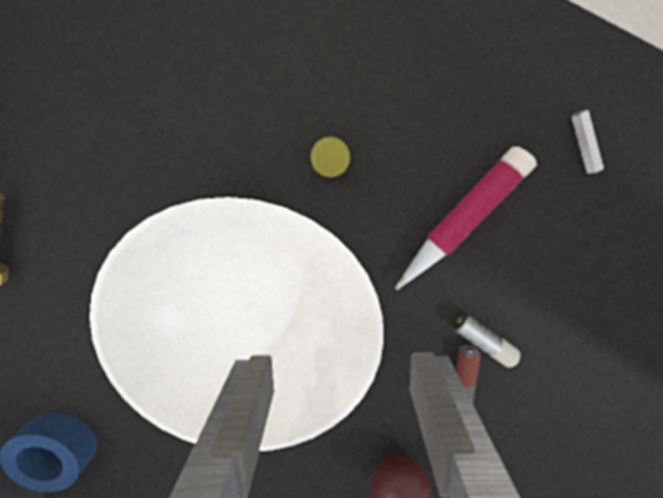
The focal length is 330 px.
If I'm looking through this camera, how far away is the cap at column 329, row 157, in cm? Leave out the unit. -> 17.9
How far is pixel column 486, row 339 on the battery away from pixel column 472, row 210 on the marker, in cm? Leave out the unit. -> 9
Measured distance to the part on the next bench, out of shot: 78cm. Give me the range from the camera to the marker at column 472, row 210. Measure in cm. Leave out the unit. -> 18.8
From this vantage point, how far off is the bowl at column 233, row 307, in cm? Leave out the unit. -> 22.3
